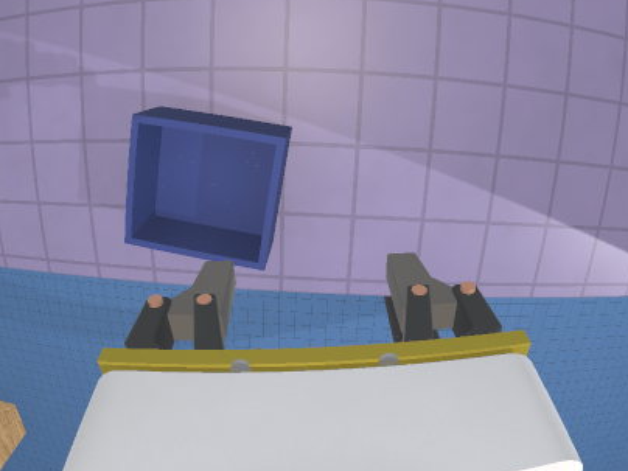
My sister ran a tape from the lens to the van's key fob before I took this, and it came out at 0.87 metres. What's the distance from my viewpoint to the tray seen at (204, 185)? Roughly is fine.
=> 0.31 metres.
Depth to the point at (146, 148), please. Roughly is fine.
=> 0.27 metres.
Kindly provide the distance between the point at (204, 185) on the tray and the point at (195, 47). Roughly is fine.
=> 0.09 metres.
